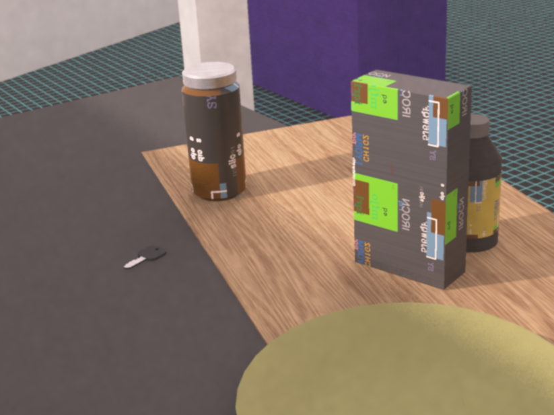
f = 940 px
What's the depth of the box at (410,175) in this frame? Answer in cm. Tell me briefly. Approximately 81 cm.
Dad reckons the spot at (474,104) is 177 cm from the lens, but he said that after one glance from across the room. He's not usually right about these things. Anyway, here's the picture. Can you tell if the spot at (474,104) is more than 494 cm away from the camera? no
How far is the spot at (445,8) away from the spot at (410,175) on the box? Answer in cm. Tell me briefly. Approximately 308 cm.
